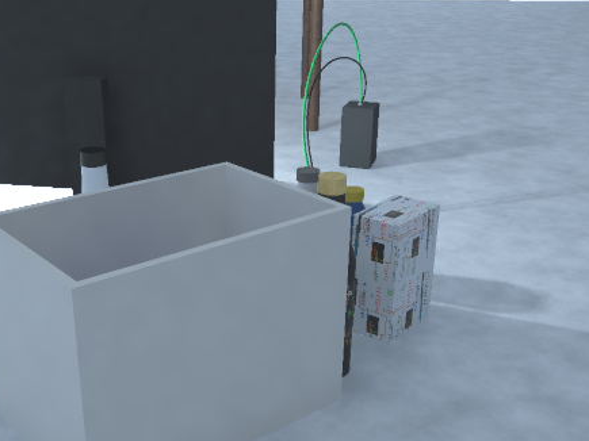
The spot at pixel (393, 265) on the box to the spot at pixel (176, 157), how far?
35.6 cm

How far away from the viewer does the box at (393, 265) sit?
94 cm

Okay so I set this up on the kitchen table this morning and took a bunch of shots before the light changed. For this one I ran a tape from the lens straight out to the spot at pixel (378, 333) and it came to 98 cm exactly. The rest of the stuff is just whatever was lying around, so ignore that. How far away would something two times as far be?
196 cm

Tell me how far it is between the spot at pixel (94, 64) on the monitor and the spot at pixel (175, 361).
54.7 cm

